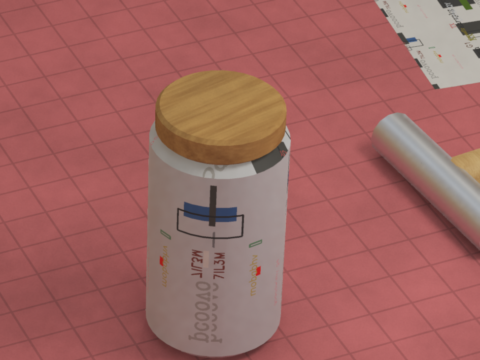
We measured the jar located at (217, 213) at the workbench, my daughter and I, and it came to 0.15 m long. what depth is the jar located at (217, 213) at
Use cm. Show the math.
Actual span = 15.0 cm, as given
Opposite edges: (215, 357), (221, 70)
Span in pixels = √((221 - 215)² + (357 - 70)²) = 287 px
Focal length ≈ 2740 px
Distance from the camera = focal length × actual span / span in pixels = 2740 × 15.0 / 287 = 143.2 cm
